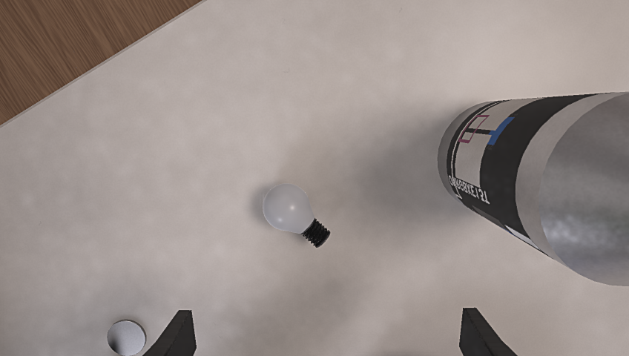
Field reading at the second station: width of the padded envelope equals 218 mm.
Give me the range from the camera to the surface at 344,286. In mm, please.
Maybe 229 mm.
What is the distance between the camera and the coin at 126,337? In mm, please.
About 230 mm.
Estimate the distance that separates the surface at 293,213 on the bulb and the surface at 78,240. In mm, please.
They're about 128 mm apart.
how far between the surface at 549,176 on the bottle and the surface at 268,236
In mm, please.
It comes to 147 mm.
